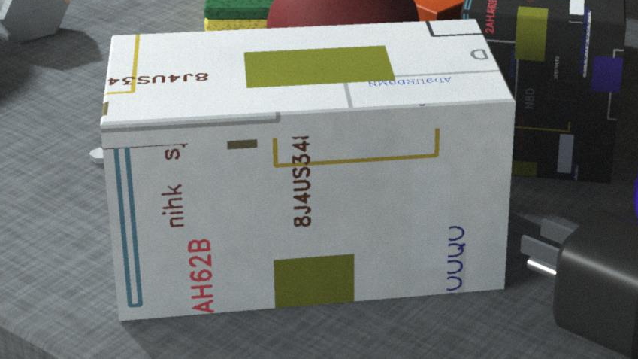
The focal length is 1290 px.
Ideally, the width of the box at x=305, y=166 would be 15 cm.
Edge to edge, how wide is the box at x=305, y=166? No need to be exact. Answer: 13 cm
